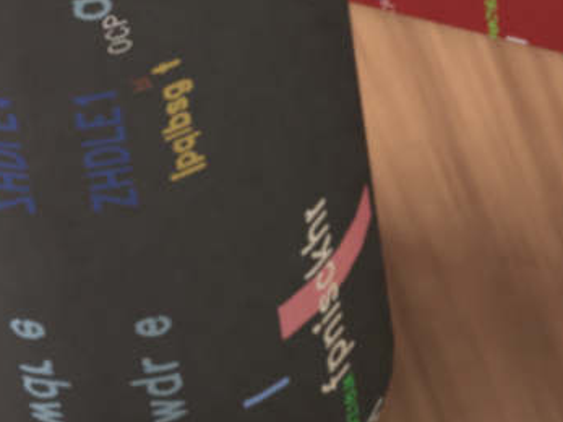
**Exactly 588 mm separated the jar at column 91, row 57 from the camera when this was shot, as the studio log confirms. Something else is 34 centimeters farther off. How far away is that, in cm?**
92.8 centimeters.

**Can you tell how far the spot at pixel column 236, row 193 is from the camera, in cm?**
61.4 centimeters.

